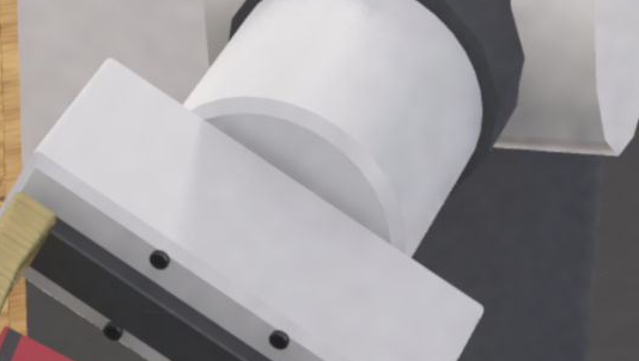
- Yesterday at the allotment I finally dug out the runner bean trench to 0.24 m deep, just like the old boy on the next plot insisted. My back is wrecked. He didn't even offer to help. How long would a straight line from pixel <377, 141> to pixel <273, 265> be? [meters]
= 0.047
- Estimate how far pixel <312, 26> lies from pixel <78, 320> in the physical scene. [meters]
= 3.106
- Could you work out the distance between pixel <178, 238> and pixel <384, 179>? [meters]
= 0.06
